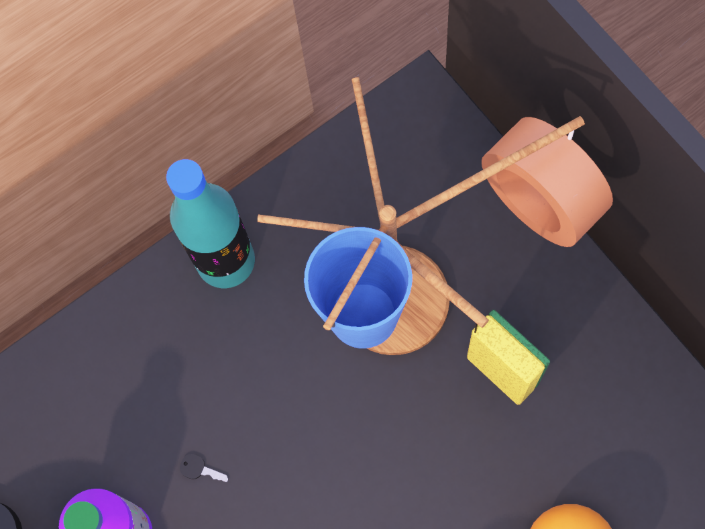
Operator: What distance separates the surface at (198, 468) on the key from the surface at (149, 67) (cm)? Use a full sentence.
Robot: Measured point to point, the surface at (198, 468) on the key and the surface at (149, 67) are 64.6 cm apart.
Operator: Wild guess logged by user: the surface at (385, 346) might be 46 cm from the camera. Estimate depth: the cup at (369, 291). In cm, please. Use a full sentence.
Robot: Relative to the camera, the cup at (369, 291) sits at a depth of 107.4 cm.
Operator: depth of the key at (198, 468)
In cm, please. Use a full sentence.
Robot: Relative to the camera, the key at (198, 468) sits at a depth of 118.2 cm.
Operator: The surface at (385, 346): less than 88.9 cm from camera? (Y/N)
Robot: N.
